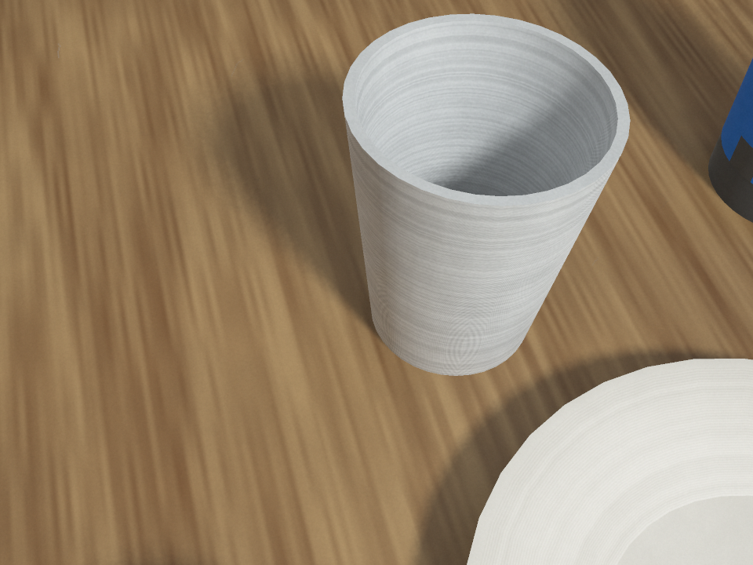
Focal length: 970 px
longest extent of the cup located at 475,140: 0.1m
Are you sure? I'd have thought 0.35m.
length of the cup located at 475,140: 0.1m
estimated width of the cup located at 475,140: 0.07m
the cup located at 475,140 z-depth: 0.29m
